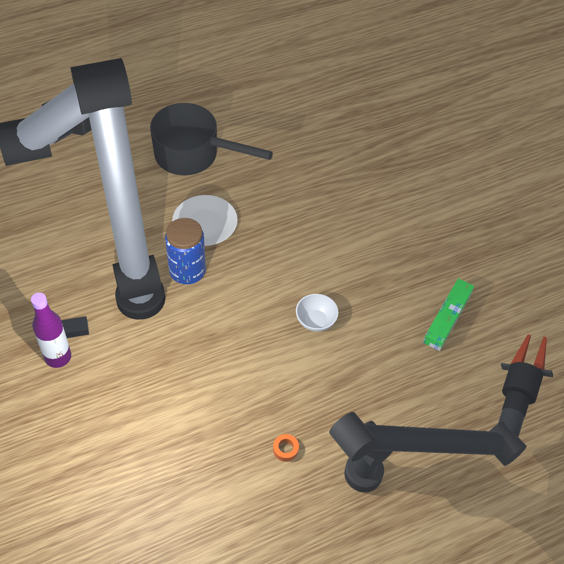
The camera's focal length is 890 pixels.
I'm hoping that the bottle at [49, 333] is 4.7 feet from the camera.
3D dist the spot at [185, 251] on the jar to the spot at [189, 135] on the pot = 1.7 feet
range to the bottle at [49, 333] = 6.1 feet
